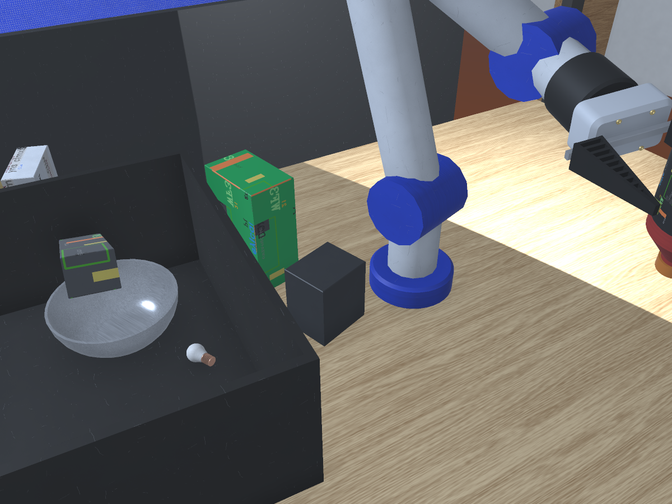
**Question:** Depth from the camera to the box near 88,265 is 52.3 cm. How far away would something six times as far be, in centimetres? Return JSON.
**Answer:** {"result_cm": 313.8}

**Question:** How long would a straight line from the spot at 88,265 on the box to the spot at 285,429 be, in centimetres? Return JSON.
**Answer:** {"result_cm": 22.6}

